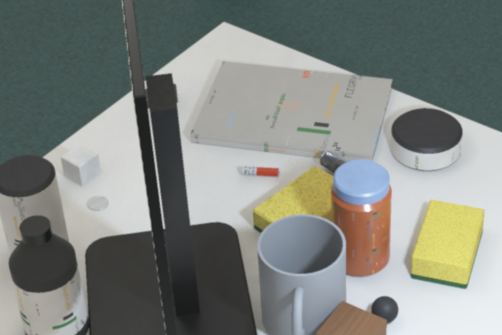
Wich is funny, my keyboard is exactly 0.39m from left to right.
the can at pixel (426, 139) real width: 0.08m
